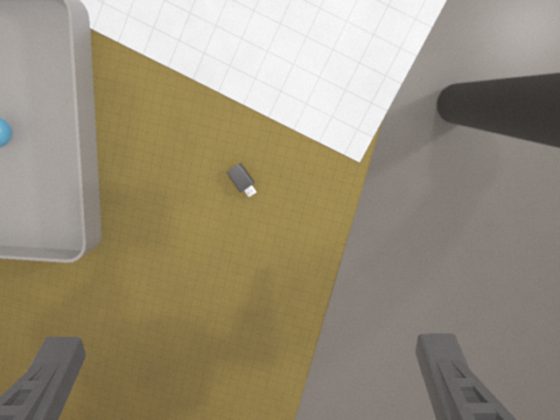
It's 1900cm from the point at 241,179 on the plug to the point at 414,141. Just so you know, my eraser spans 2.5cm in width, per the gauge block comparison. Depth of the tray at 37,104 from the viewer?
It's 42.7cm away.
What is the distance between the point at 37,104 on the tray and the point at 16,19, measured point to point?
The distance is about 7cm.
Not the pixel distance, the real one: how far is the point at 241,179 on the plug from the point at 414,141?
About 83.7cm, going by the photo. Is 1900cm a typo?
